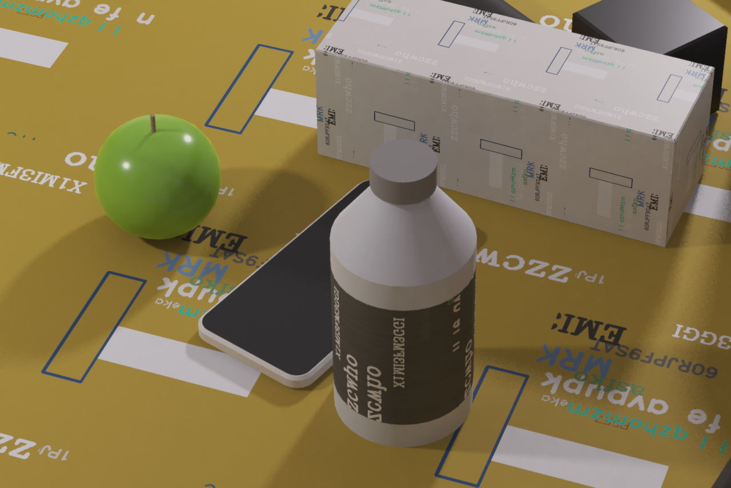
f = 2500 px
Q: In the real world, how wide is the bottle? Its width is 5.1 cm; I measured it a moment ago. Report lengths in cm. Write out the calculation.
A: Actual size ≈ 5.1 cm (your figure)
No estimate is needed, so the answer is 5.1 cm.
